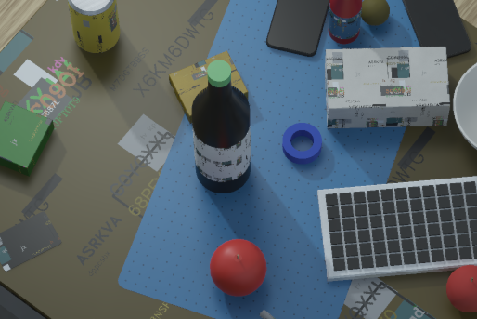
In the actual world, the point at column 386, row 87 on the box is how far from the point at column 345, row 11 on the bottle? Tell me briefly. Around 0.12 m, point to point.
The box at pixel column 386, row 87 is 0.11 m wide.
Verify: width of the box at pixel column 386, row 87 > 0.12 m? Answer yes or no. No
